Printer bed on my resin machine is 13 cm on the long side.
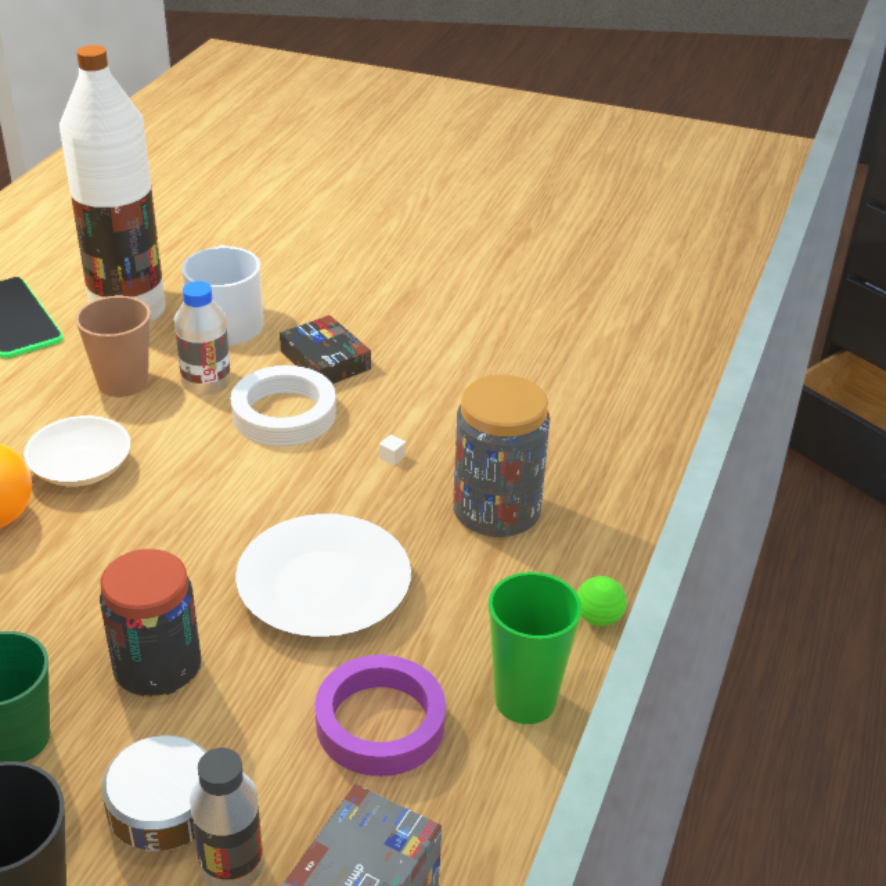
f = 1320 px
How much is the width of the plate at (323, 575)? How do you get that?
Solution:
Distance from the camera ~ 116.8 cm
Opposite edges: (237, 575), (410, 575)
Span in pixels = 410 - 237 = 173 px
Actual span = distance from the camera * span in pixels / focal length = 116.8 * 173 / 1320 = 15.3 cm
